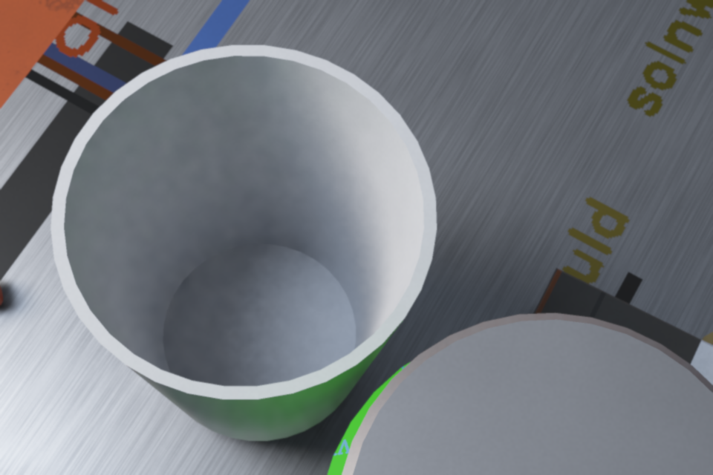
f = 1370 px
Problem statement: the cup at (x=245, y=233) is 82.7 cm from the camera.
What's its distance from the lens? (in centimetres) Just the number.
82.7
